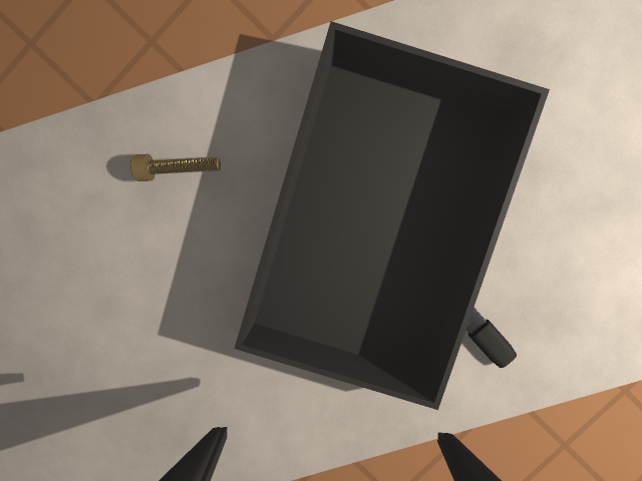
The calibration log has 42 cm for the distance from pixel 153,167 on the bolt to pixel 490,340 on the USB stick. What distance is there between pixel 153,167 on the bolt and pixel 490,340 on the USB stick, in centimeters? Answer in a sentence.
The Euclidean distance from pixel 153,167 on the bolt to pixel 490,340 on the USB stick measures 42 centimeters.
